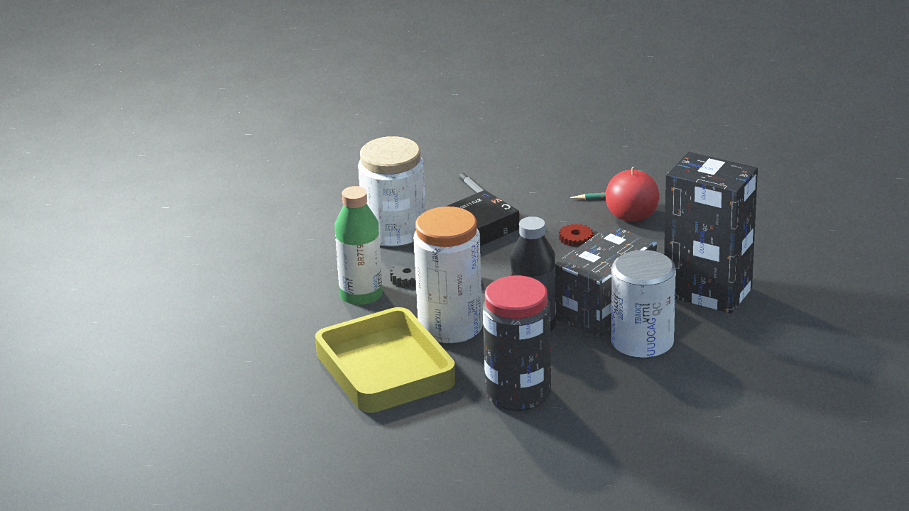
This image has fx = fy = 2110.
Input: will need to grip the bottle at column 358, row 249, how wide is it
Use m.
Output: It's about 0.05 meters across.
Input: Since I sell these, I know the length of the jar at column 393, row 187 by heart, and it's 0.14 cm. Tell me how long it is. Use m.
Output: 0.14 cm can't be right. It looks like about 0.14 meters.
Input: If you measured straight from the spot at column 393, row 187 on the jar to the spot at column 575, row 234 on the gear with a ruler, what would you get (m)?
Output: About 0.25 meters, straight-line.
